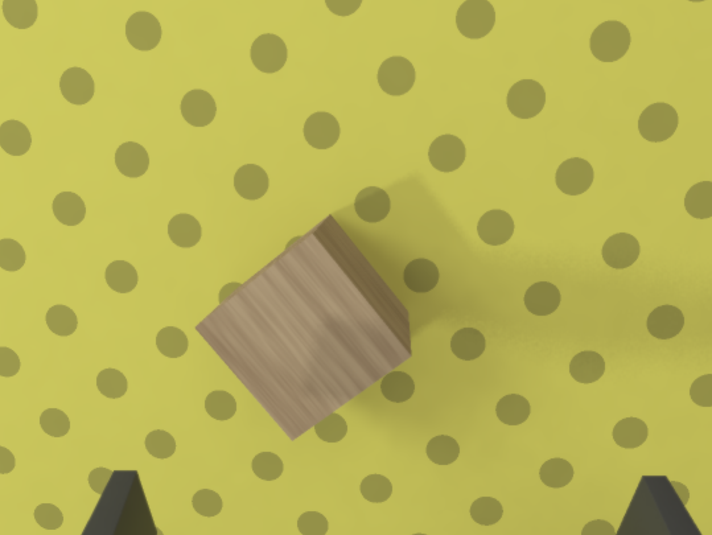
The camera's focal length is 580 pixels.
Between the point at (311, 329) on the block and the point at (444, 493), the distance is 99 mm.
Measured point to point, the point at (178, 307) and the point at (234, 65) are 86 mm apart.
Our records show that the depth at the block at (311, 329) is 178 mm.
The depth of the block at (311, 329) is 178 mm.
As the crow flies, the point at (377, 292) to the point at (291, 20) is 100 mm.
